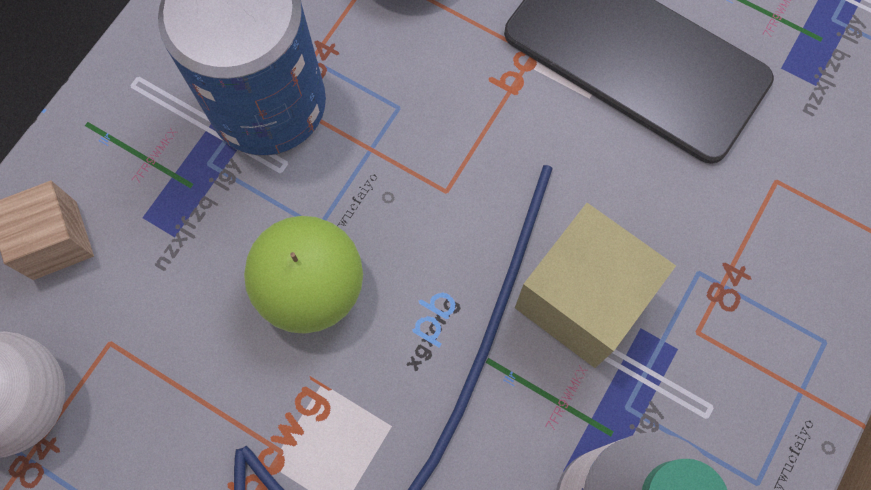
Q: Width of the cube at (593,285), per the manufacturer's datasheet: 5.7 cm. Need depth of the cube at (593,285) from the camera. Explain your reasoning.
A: Real span = 5.7 cm, as given
Endpoints: (548, 251), (637, 318)
Apparent span = √((637 - 548)² + (318 - 251)²) = 111 px
Focal length ≈ 880 px
Distance from the camera = focal length × real span / apparent span = 880 × 5.7 / 111 = 45.2 cm
